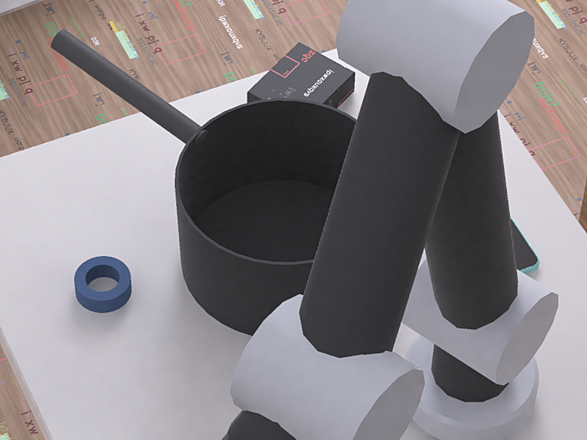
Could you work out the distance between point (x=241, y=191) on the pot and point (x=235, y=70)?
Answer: Approximately 110 cm.
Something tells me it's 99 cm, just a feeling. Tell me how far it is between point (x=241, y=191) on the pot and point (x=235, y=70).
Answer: Approximately 110 cm.
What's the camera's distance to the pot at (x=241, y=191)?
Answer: Approximately 207 cm.
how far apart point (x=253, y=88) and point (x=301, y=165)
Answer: Approximately 11 cm.
